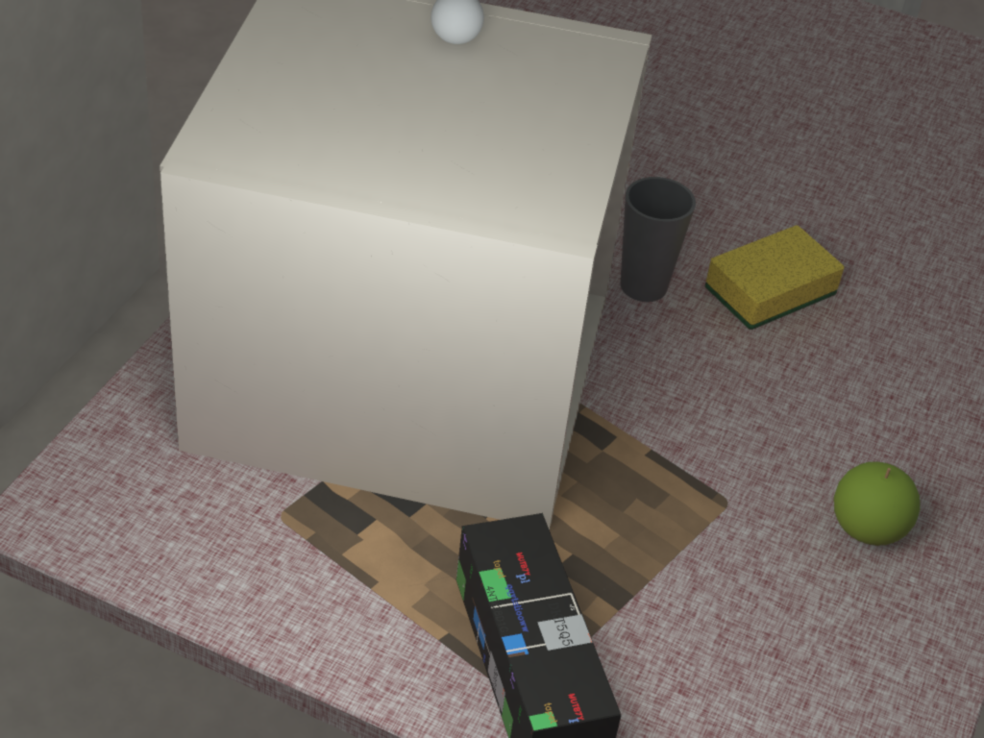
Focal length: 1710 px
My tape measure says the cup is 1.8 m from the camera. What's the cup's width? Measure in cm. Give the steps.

Distance = 180.0 cm (from the question)
Edge pixels: (622, 237), (683, 241)
Apparent size = sqrt((683 - 622)^2 + (241 - 237)^2) = 61 px
Physical size = distance * apparent size / focal length = 180.0 * 61 / 1710 = 6.4 cm
